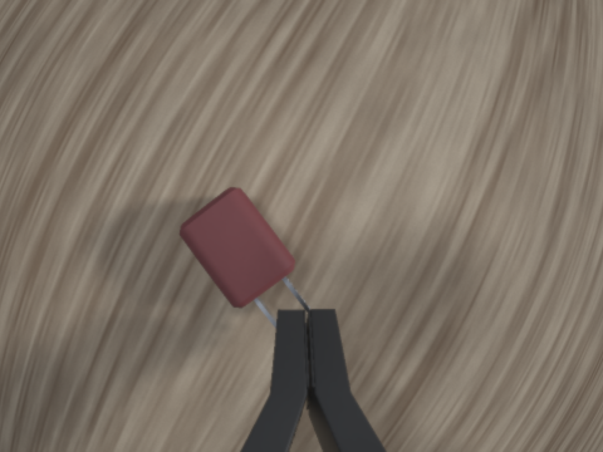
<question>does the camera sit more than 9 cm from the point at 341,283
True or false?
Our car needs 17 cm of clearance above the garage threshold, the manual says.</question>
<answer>true</answer>
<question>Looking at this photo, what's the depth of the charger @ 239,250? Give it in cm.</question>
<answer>Its depth is about 11.6 cm.</answer>
